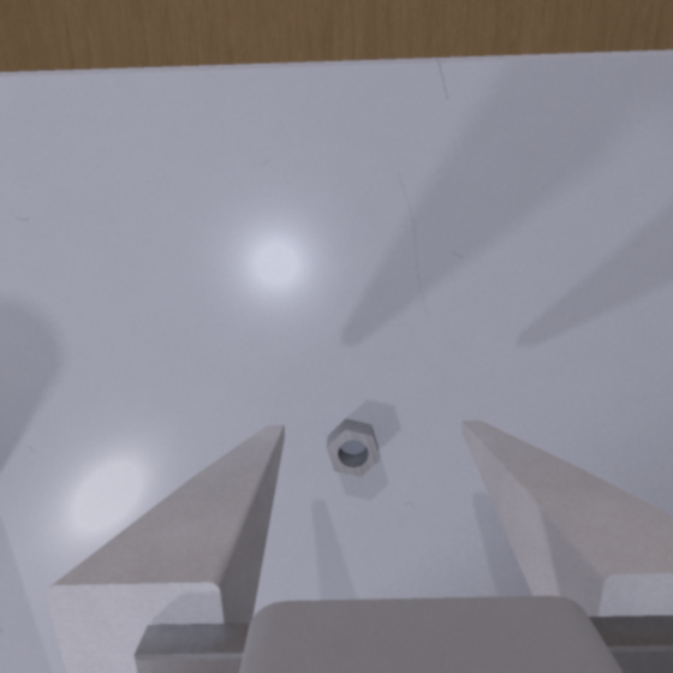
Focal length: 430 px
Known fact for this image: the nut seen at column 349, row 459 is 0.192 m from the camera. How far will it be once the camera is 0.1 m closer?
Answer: That comes to 0.092 m.
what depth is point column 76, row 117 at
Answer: That's 0.162 m.
